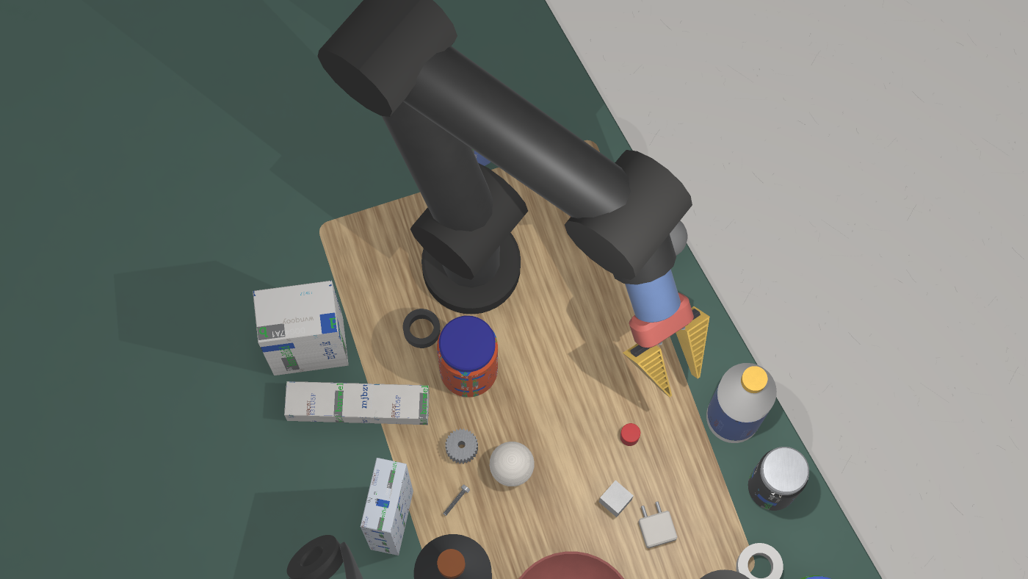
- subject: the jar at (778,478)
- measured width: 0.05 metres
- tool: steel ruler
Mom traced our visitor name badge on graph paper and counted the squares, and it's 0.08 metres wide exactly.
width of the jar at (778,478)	0.05 metres
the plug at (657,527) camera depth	1.81 metres
